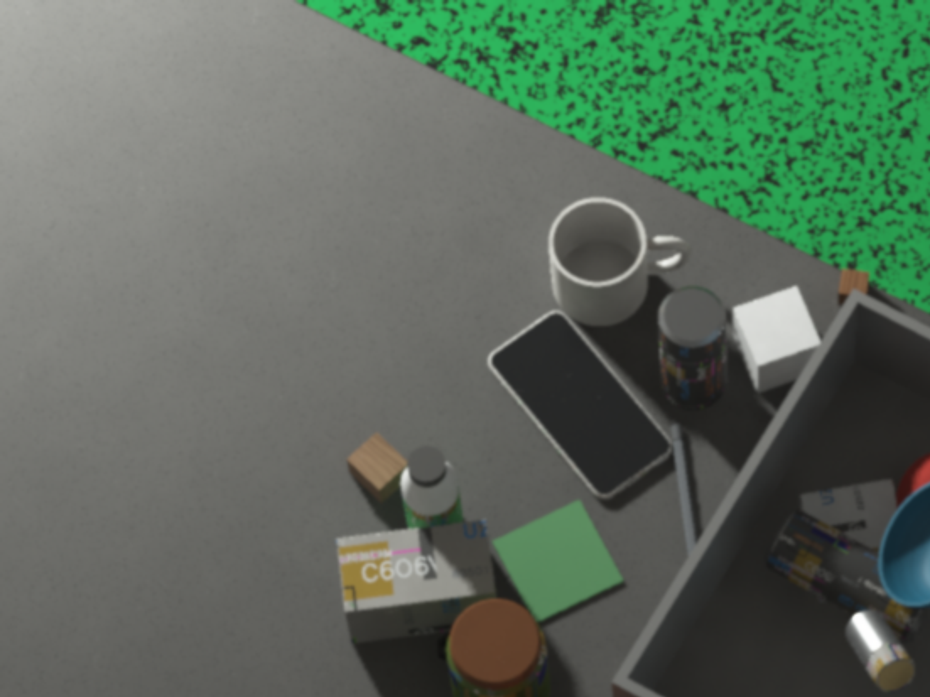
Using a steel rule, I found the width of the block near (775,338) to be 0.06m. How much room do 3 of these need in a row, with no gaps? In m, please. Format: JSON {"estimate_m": 0.18}
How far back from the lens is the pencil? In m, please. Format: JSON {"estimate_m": 3.71}
